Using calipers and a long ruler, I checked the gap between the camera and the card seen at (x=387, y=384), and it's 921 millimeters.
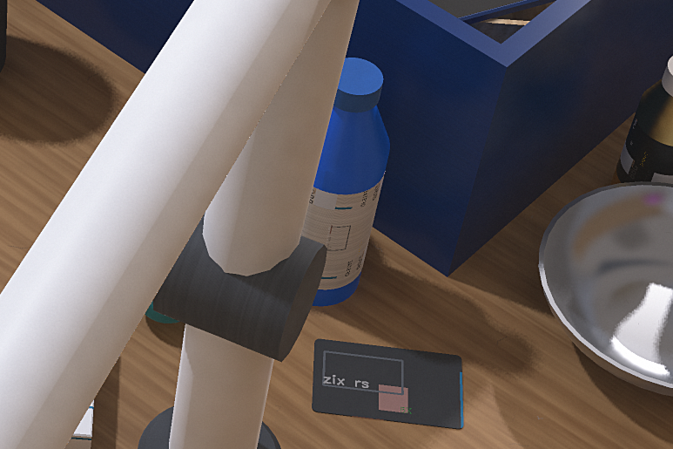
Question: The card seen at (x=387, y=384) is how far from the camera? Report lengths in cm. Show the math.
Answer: Distance from the camera = 92.1 cm (given)
So the depth is 92.1 cm.
